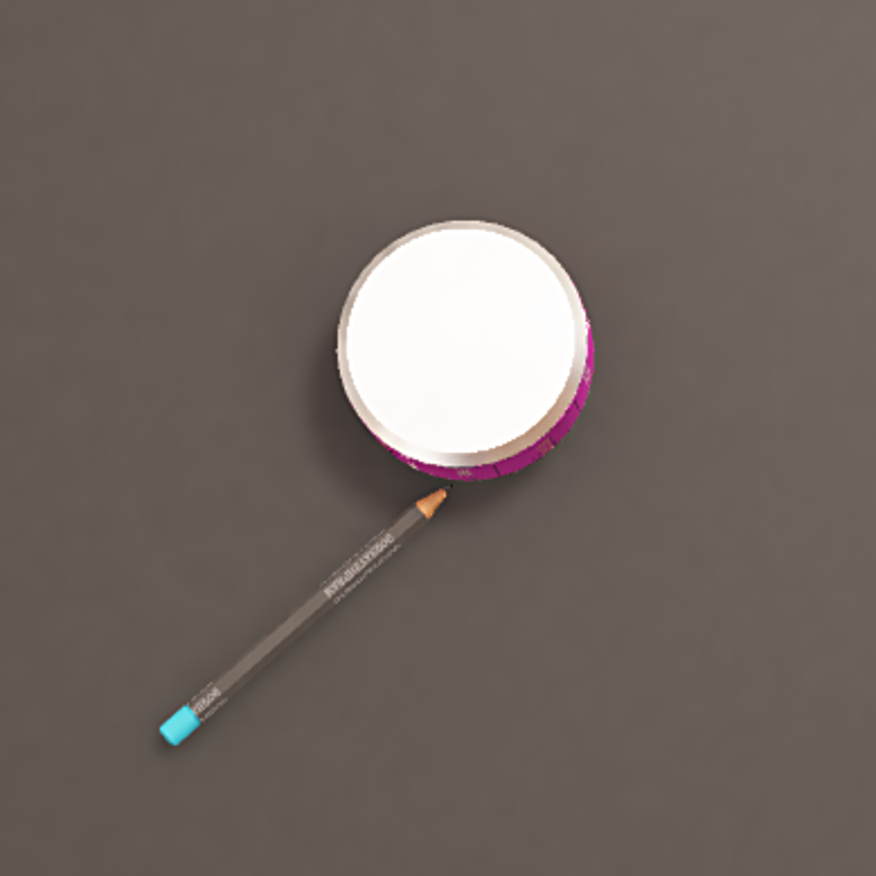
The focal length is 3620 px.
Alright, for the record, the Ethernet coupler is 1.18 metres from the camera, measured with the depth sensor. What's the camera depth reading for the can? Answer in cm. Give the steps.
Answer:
Real size ≈ 8.4 cm
Endpoints: (353, 406), (577, 295)
Size in pixels = √((577 − 353)² + (406 − 295)²) = 250 px
Distance = focal length × real size ÷ size in pixels = 3620 × 8.4 ÷ 250 = 121.6 cm
